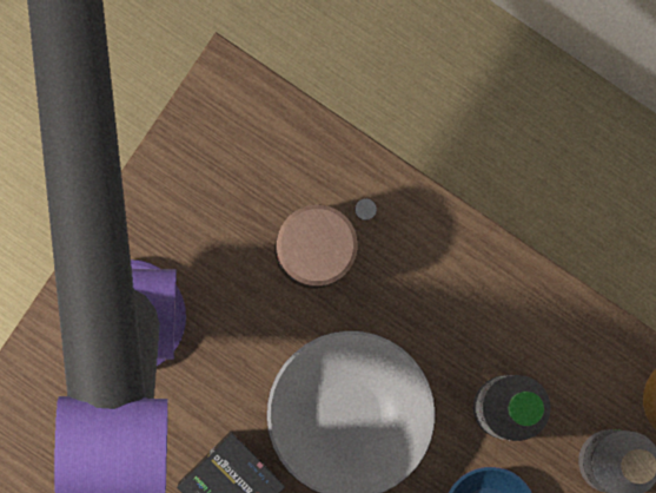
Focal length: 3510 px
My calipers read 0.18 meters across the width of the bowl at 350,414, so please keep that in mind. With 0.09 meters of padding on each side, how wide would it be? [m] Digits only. 0.36
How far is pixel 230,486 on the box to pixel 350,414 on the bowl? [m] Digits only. 0.27
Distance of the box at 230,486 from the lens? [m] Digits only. 3.65
